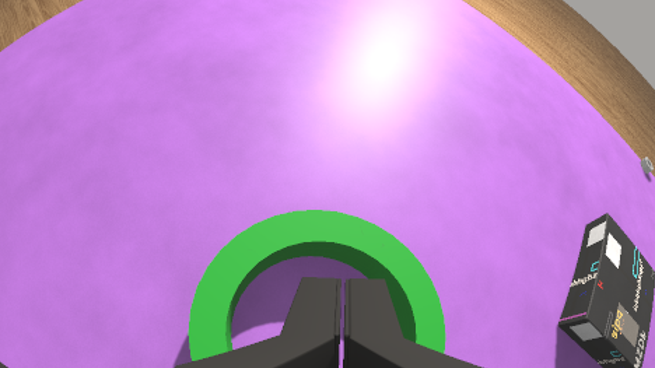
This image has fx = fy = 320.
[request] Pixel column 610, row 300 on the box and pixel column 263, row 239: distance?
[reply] Roughly 21.7 cm.
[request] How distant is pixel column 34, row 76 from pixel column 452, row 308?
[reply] Roughly 32.3 cm.
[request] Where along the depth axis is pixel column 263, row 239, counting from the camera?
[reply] Roughly 12.9 cm.
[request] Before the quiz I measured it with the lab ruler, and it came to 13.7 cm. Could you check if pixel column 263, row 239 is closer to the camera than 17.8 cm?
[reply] Yes.
